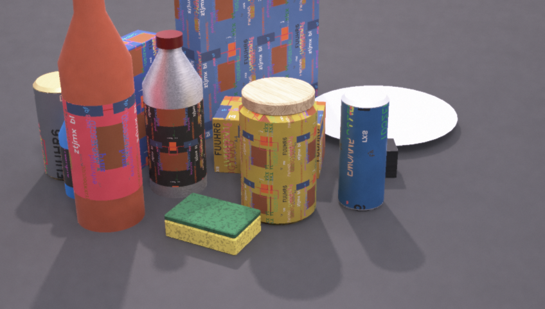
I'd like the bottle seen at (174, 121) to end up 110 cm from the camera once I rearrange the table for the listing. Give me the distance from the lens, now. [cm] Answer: 93.7 centimetres.
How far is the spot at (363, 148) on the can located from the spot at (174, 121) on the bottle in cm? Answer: 21.4 centimetres.
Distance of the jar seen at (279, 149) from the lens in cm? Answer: 87.5 centimetres.
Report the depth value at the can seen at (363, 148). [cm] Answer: 90.9 centimetres.
